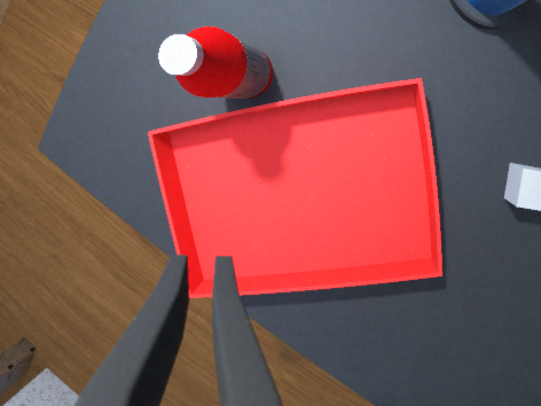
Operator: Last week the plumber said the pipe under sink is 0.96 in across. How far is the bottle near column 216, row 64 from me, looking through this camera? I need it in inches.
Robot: 11.7 in
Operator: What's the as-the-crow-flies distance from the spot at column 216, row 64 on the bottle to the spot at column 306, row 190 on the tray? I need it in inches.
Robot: 8.3 in
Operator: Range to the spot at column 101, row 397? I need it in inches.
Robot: 2.8 in
